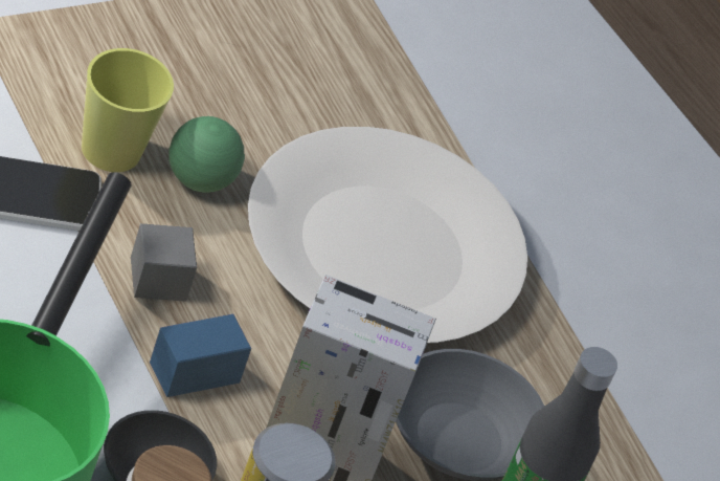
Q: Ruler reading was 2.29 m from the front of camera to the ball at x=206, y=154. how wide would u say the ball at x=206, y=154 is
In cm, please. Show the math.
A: Distance from the camera = 229.0 cm (given)
Endpoints: (180, 180), (233, 128)
Size in the image = sqrt((233 - 180)^2 + (180 - 128)^2) = 74 px
Focal length: about 3220 px
Physical size = distance from the camera * size in the image / focal length = 229.0 * 74 / 3220 = 5.3 cm
